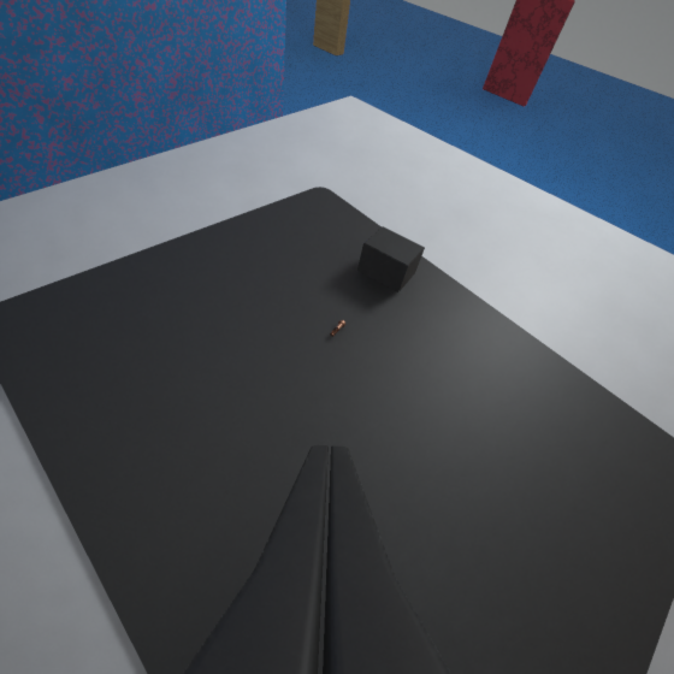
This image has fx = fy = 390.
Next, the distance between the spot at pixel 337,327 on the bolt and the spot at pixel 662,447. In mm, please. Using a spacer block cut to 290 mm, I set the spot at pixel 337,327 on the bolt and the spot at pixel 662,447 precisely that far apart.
290 mm.

